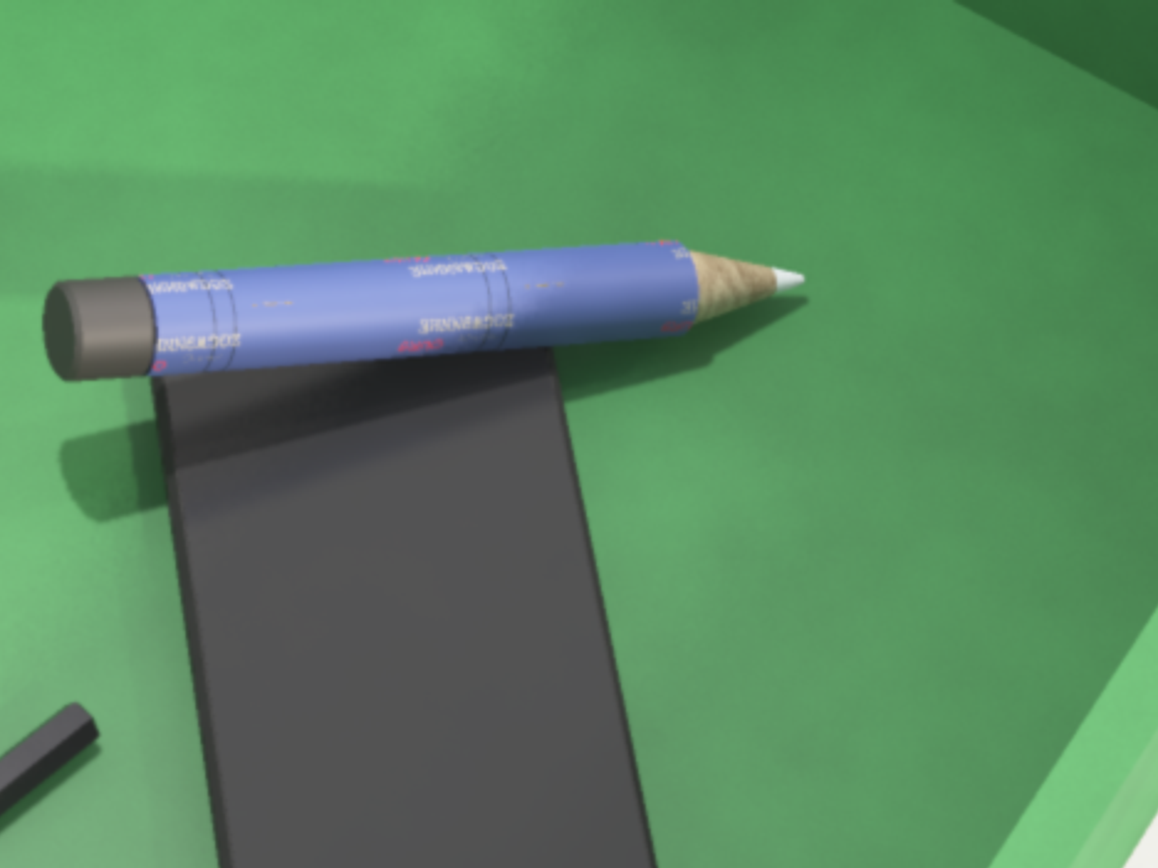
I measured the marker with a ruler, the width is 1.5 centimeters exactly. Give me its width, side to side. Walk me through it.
Actual span = 1.5 cm, as given
Answer: 1.5 cm
